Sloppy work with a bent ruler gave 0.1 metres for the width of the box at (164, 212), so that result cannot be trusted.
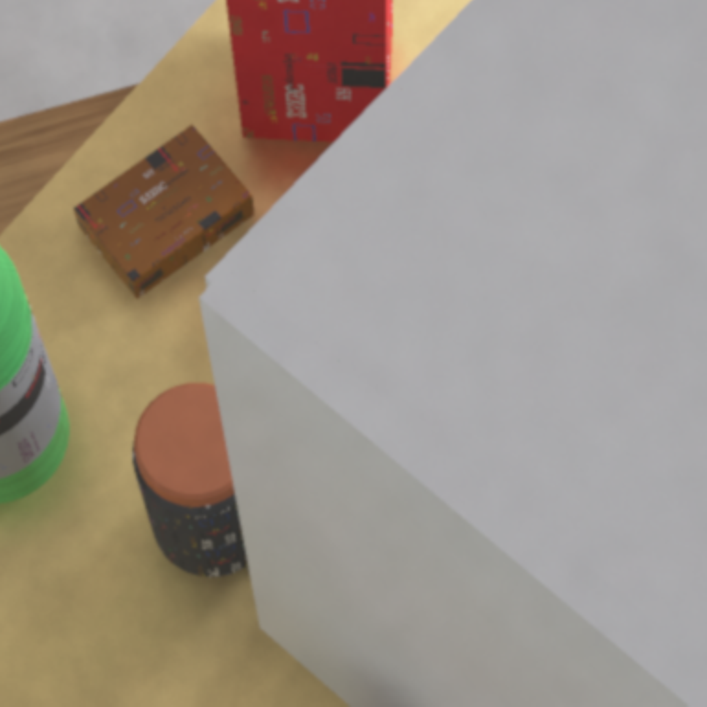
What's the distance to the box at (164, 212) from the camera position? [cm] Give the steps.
Actual span ≈ 7.9 cm
Endpoints: (103, 255), (227, 166)
Span in the image = √((227 - 103)² + (255 - 166)²) = 153 px
Focal length ≈ 2580 px
Distance from the camera = focal length · actual span / span in the image = 2580 · 7.9 / 153 = 133.2 cm
